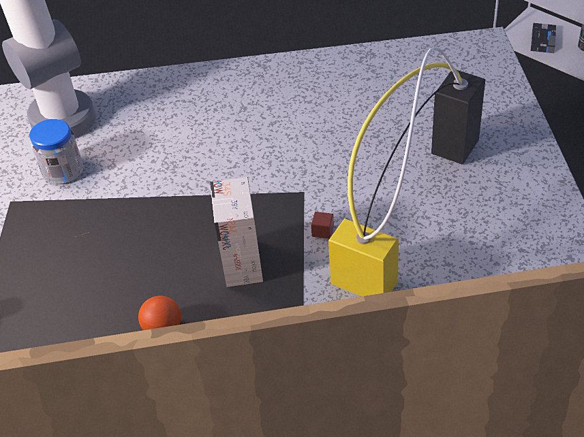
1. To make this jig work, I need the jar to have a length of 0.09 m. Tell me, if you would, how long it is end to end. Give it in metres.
0.12 m
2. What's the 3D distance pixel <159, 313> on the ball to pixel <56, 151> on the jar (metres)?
0.42 m
